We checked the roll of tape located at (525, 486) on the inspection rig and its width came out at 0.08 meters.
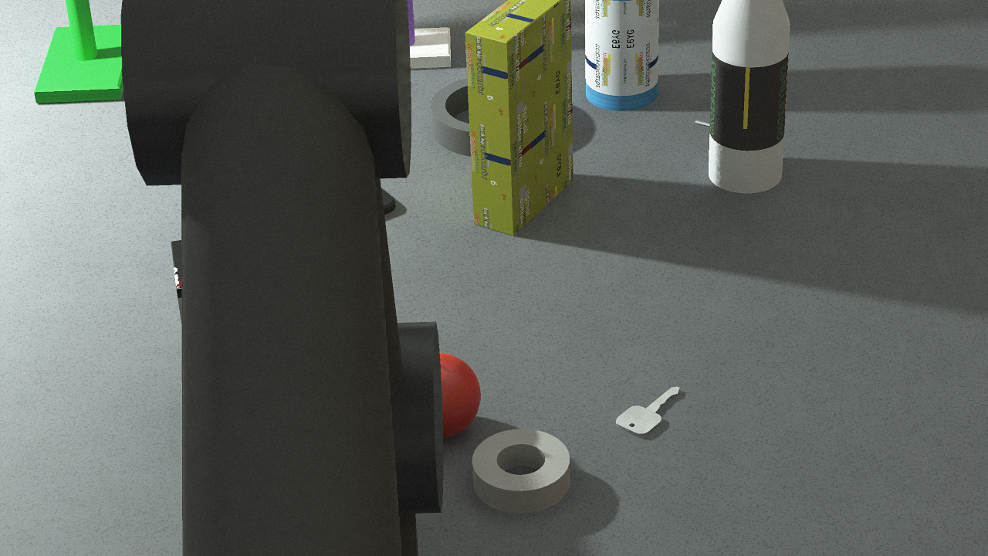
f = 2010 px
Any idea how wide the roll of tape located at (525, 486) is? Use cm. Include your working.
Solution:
Real size = 8.0 cm (as stated)
So the width is 8.0 cm.
